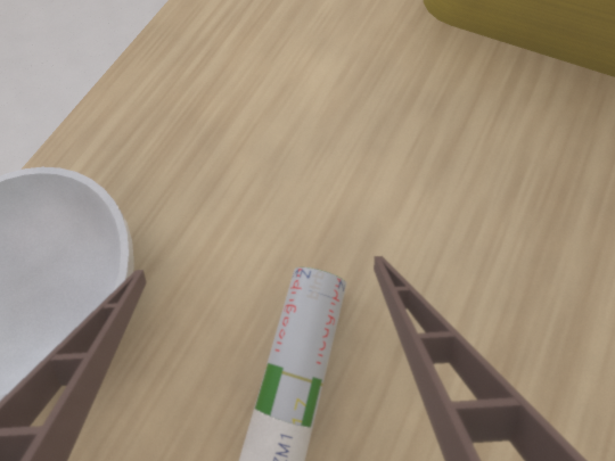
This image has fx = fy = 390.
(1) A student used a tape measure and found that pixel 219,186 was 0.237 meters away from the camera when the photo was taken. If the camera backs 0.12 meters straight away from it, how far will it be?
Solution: 0.357 meters
